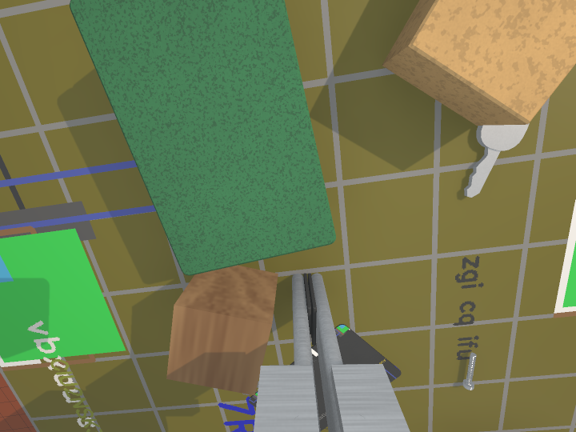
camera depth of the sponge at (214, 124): 89 millimeters.
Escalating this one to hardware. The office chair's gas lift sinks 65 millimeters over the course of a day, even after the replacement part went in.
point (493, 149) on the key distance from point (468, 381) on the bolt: 137 millimeters.
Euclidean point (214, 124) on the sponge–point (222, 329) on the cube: 79 millimeters.
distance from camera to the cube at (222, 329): 109 millimeters.
